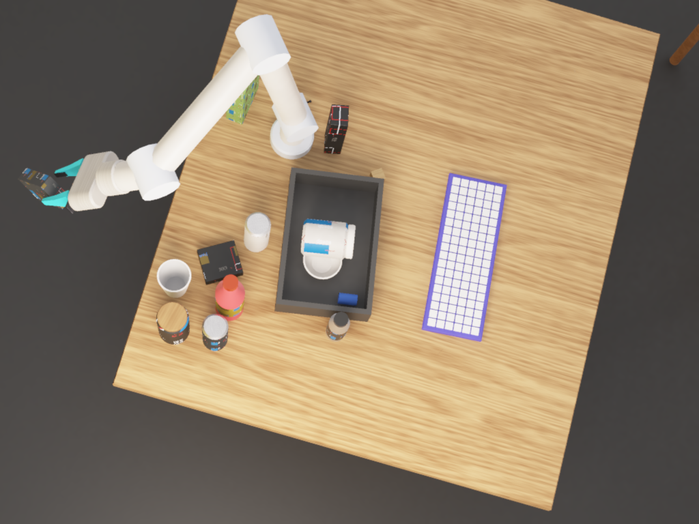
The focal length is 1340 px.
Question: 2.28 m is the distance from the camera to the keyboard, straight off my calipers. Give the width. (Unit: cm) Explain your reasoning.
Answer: Depth: about 228.0 cm (from the question)
Edges: (435, 252), (493, 262)
Size in the image = sqrt((493 - 435)^2 + (262 - 252)^2) = 59 px
Physical size = depth * size in the image / focal length = 228.0 * 59 / 1340 = 10.0 cm
